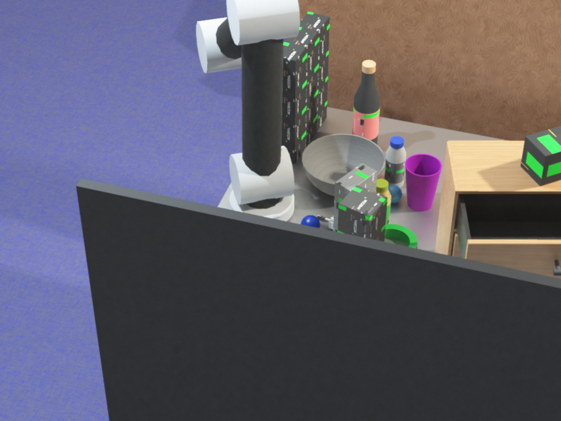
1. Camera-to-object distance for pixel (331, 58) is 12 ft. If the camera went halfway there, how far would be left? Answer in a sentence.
It works out to 6 ft.
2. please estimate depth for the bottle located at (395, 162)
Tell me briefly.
Depth: 10.6 ft.
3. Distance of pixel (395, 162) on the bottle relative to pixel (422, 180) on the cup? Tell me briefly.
0.4 ft
